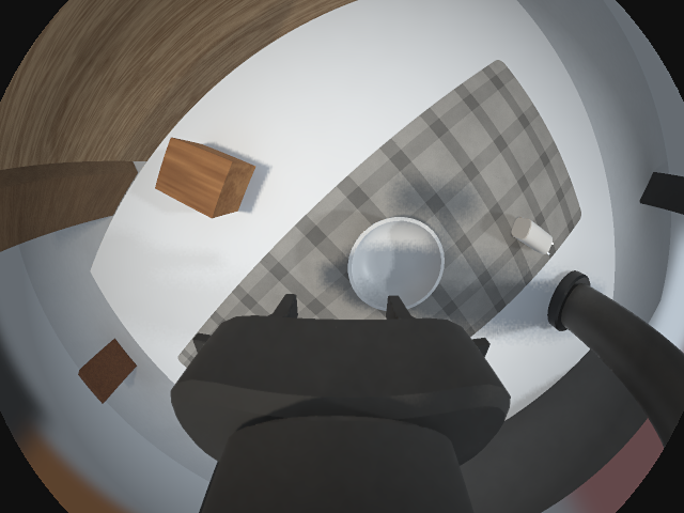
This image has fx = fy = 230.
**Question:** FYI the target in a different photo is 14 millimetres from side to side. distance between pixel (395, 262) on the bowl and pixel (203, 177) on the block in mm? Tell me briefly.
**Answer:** About 174 millimetres, straight-line.

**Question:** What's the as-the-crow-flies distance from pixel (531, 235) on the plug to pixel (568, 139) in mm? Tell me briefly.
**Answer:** Straight line: 157 millimetres.

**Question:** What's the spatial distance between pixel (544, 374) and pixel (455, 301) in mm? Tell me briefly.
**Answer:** Close to 305 millimetres.

